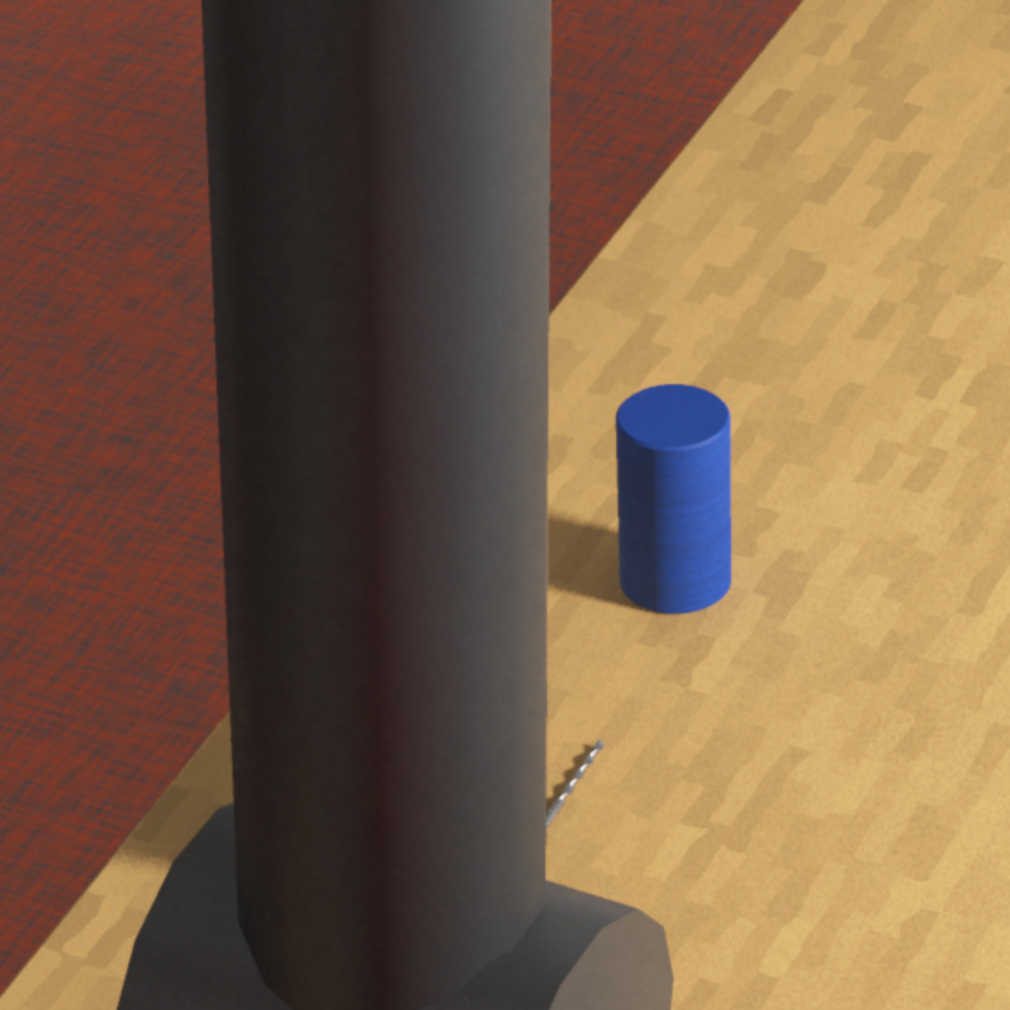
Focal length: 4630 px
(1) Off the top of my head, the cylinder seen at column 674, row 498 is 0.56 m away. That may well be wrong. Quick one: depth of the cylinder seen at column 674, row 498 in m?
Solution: 1.47
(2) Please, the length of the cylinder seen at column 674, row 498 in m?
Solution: 0.07
